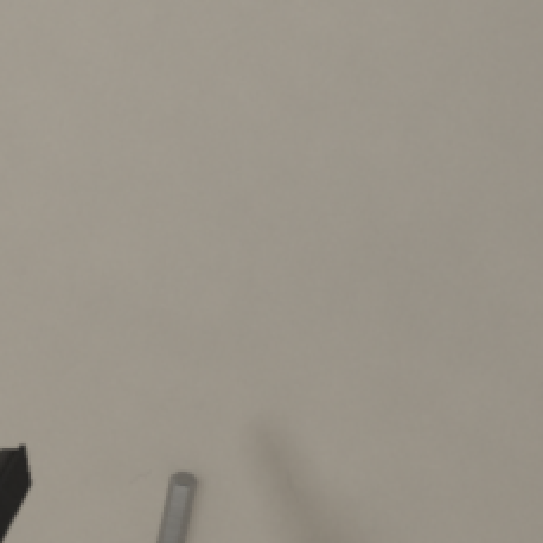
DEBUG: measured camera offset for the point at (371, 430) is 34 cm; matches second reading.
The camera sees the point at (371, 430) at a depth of 34 cm.
